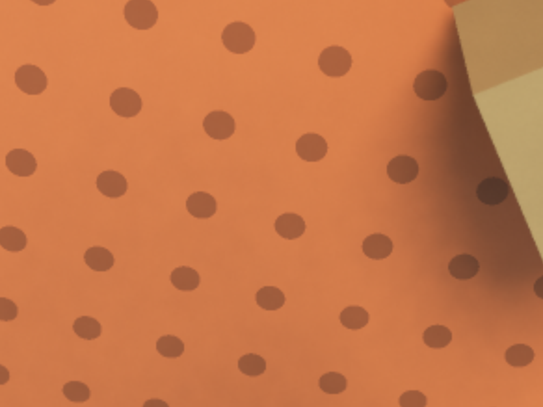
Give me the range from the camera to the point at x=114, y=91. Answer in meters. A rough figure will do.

0.2m

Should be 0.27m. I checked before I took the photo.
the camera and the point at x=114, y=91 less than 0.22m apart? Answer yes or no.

no

